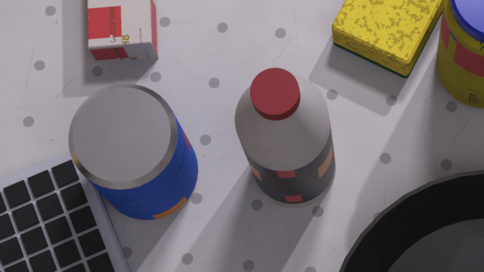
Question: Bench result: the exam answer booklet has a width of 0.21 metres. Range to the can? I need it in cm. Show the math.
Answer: Real size ~ 7.1 cm
Edges: (96, 188), (174, 114)
Apparent size = sqrt((174 - 96)**2 + (188 - 114)**2) = 108 px
Focal length ~ 1260 px
Distance = focal length * real size / apparent size = 1260 * 7.1 / 108 = 82.8 cm
